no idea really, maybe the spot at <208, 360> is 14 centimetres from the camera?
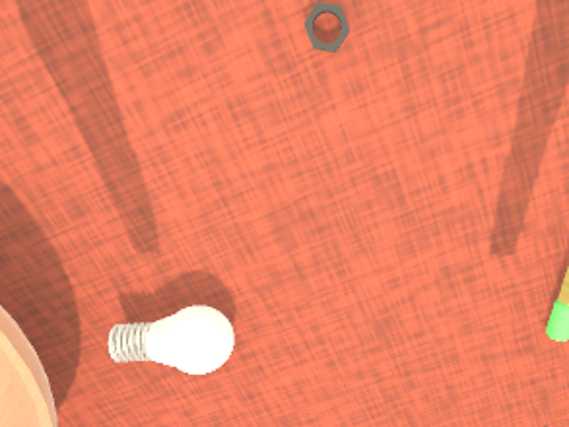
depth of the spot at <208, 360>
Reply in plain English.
The camera is 13.3 centimetres from the spot at <208, 360>.
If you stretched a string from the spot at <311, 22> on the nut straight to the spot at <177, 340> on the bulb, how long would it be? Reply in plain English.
9 centimetres
